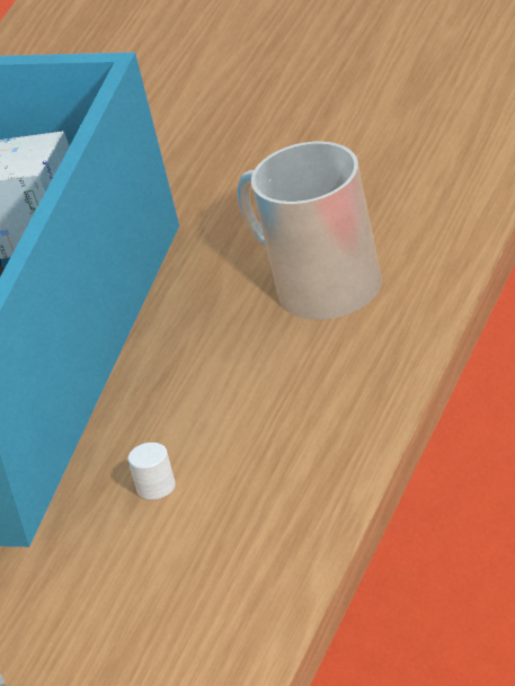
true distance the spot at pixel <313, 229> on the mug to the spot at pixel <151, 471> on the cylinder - 0.8 ft.
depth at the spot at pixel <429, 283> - 7.8 ft.
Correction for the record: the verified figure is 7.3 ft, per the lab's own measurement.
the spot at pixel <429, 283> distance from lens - 7.3 ft.
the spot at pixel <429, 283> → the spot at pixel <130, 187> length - 0.8 ft.
